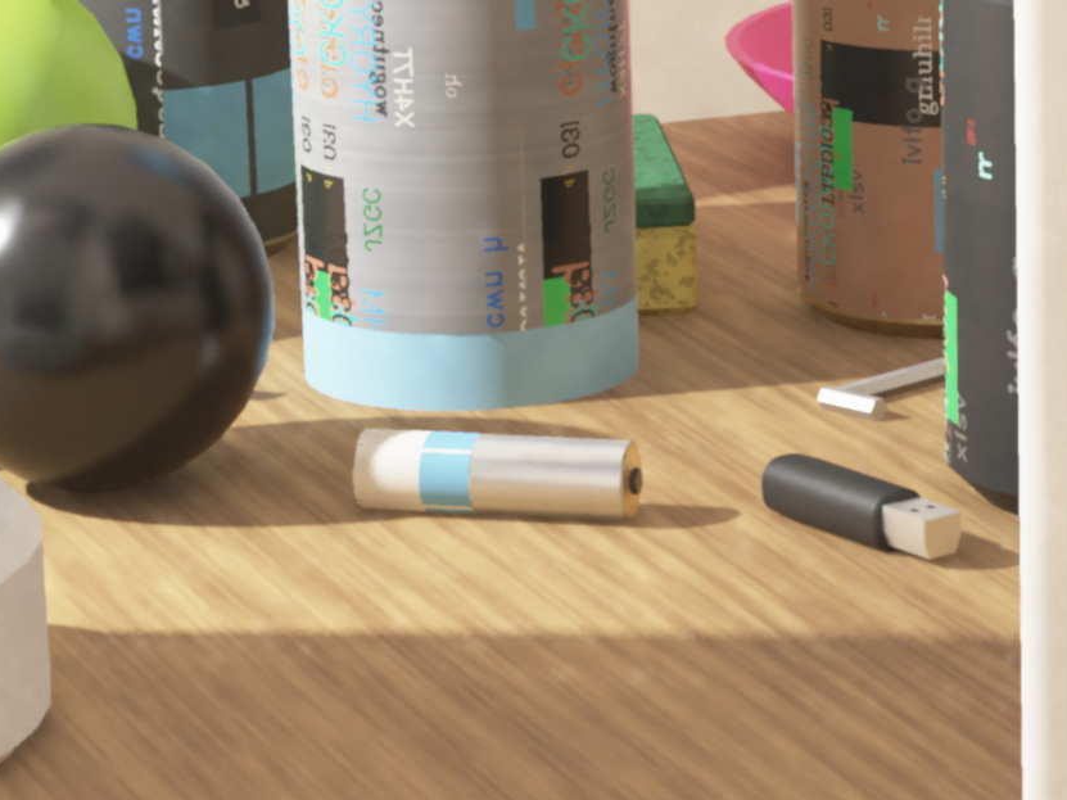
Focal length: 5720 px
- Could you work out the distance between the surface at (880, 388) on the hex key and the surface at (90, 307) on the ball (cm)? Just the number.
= 16.6
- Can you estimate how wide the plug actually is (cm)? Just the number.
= 1.1
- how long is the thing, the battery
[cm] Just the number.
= 5.2
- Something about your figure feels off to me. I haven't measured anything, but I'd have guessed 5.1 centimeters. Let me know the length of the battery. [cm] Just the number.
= 5.2
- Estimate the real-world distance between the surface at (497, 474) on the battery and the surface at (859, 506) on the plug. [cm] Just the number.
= 6.7
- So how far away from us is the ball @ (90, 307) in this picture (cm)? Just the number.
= 100.5
